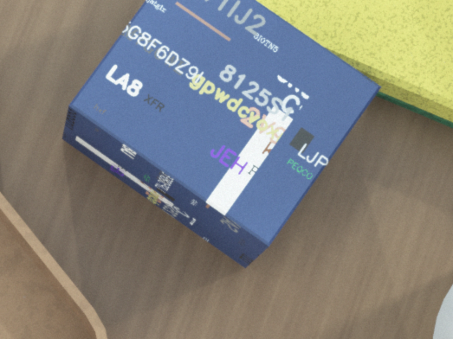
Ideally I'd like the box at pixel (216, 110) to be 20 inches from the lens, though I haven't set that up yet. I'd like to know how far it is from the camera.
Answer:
The box at pixel (216, 110) sits 23.2 inches from the camera.
